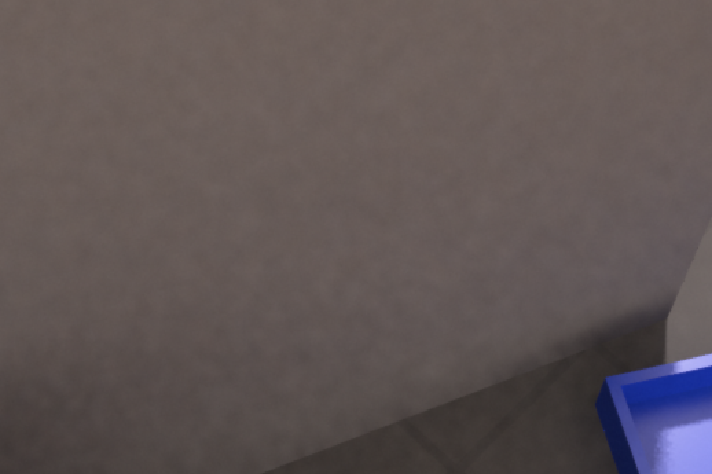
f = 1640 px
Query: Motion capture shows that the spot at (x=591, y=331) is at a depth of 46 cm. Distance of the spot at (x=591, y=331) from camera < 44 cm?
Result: Nope
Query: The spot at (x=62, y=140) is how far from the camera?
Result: 27 cm
